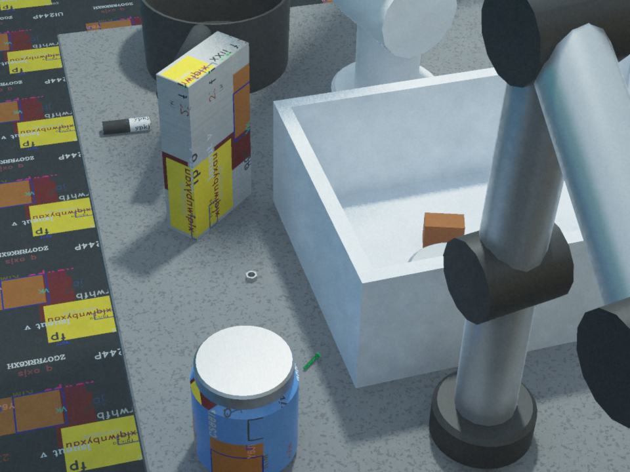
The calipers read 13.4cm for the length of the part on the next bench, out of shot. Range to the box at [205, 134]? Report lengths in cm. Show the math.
True span ≈ 18.5 cm
Endpoints: (202, 42), (205, 233)
Span in the image = √((205 − 202)² + (233 − 42)²) = 191 px
Focal length ≈ 1200 px
Depth = focal length × true span ÷ span in the image = 1200 × 18.5 ÷ 191 = 116.2 cm
